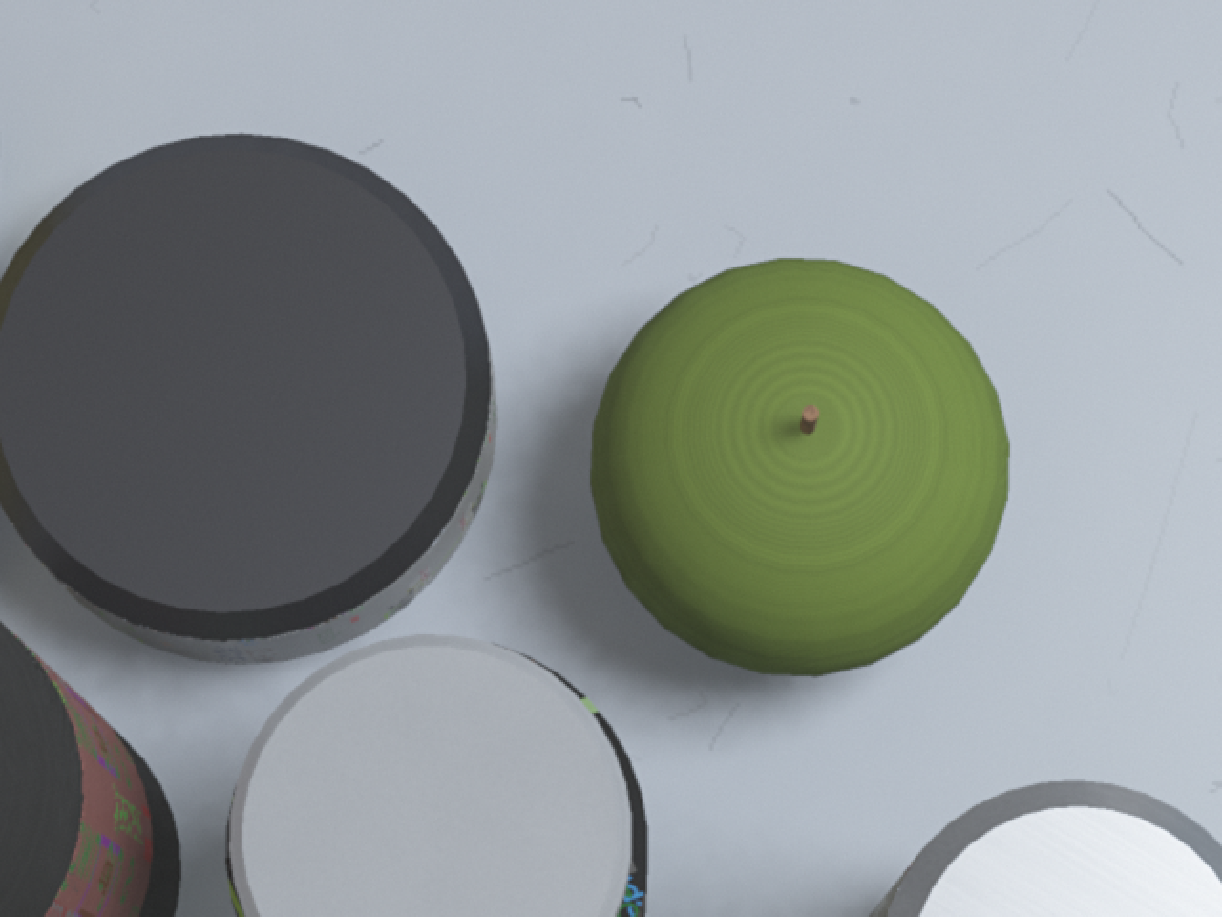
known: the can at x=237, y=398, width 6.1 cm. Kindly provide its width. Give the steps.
Actual size = 6.1 cm, as given
No estimate is needed, so the answer is 6.1 cm.
